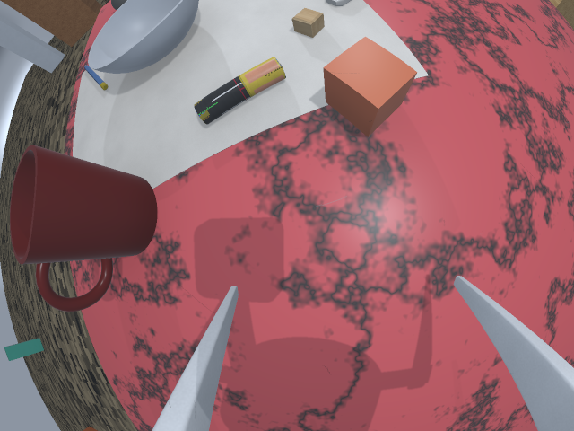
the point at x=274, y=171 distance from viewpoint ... 146 mm
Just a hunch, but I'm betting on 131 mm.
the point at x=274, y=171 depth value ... 146 mm
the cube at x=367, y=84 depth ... 101 mm
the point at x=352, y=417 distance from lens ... 123 mm
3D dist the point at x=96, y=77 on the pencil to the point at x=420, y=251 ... 385 mm
